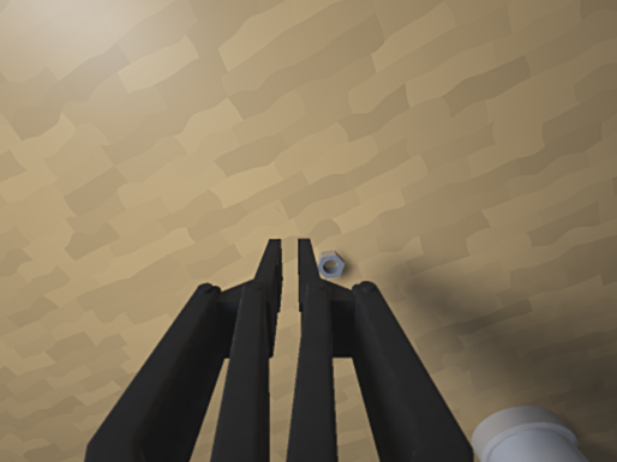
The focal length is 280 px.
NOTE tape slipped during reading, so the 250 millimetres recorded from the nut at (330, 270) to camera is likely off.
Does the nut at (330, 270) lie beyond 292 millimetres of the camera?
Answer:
no
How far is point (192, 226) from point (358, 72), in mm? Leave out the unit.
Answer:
160
